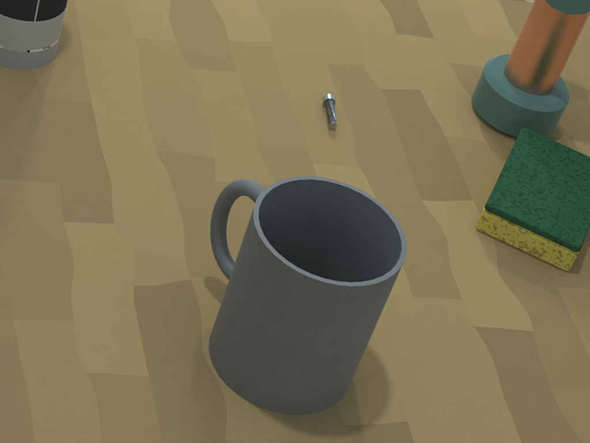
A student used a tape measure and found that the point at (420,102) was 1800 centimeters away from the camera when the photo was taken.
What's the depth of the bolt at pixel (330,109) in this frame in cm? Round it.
108 centimeters
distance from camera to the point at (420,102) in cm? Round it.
Roughly 114 centimeters. The 1800 centimeters figure must have the wrong number or unit.
